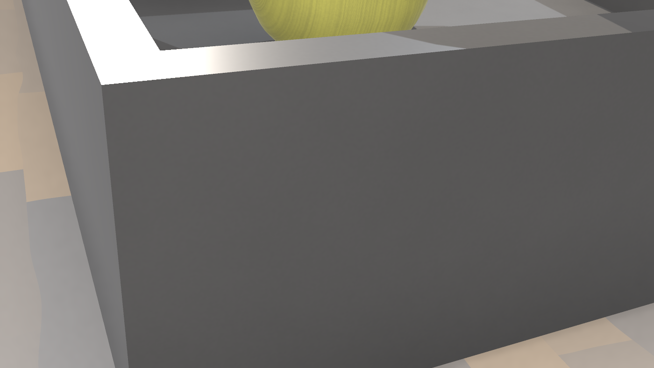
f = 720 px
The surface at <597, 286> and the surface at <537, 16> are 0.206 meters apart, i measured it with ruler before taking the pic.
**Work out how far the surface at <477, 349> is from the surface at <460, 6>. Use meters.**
0.221 meters

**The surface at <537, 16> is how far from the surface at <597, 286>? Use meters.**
0.206 meters

